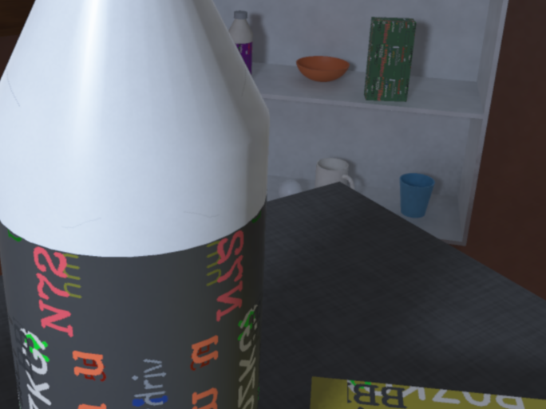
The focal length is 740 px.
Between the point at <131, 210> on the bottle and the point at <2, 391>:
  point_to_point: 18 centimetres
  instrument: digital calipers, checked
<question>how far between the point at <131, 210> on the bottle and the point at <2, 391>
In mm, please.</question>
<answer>180 mm</answer>
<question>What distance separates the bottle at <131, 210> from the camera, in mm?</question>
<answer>Approximately 152 mm</answer>
